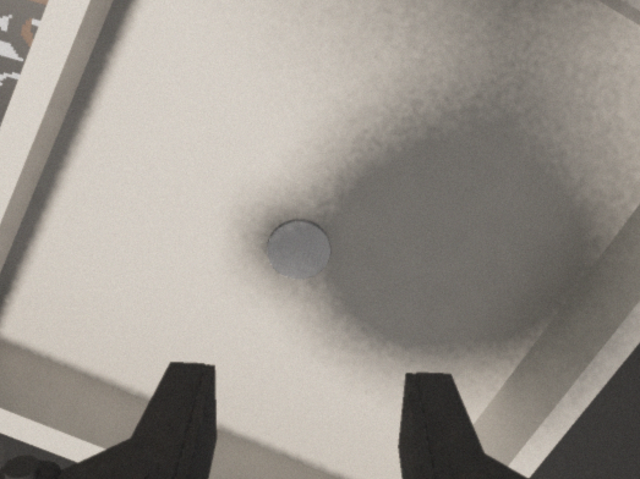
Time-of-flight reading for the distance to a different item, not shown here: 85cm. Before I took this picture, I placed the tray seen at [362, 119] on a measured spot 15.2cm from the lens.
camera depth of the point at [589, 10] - 14.4cm
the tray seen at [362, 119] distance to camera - 15.2cm
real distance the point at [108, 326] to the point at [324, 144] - 6.7cm
